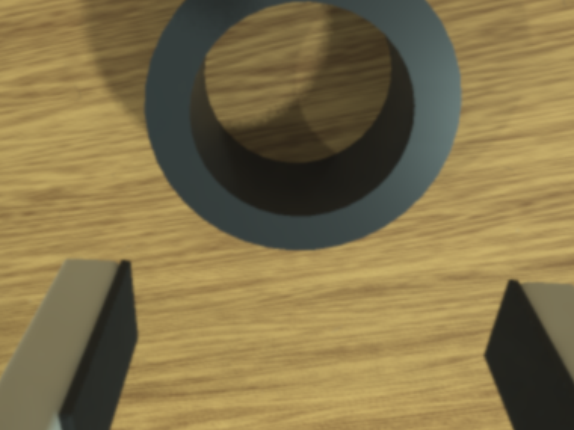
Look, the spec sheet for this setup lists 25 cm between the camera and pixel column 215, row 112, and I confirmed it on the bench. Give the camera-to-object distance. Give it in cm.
Pixel column 215, row 112 has a depth from the camera of 25 cm.
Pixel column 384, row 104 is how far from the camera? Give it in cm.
Along the camera's viewing axis, pixel column 384, row 104 is 24.8 cm out.
